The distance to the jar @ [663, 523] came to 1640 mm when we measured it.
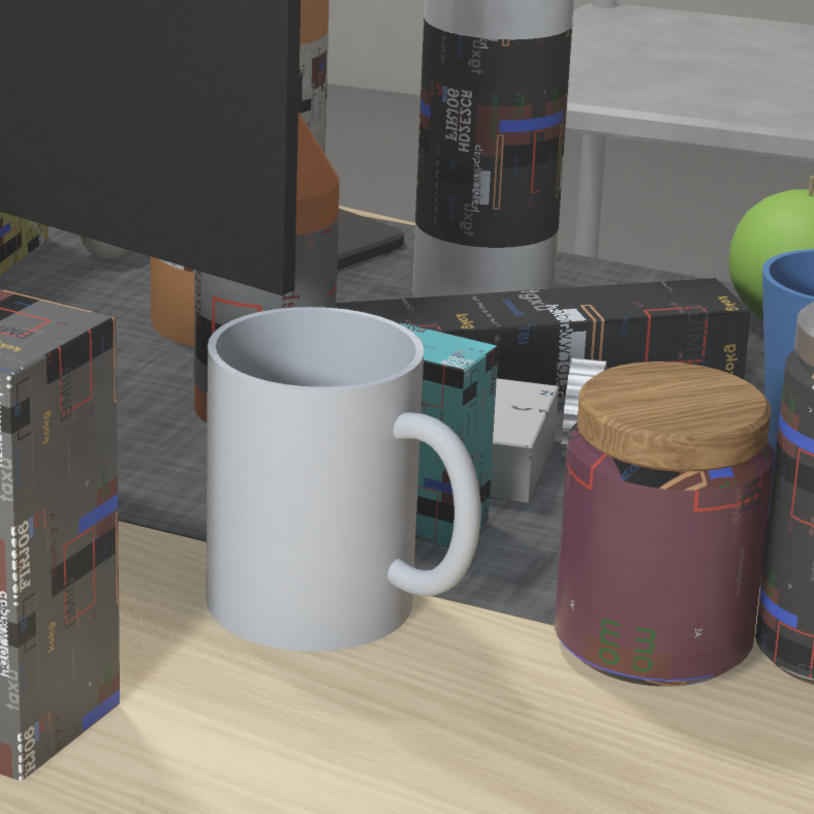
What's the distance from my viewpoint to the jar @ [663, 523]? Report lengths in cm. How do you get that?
Depth ≈ 164.0 cm, as given
There's nothing to calculate: the depth is 164.0 cm.
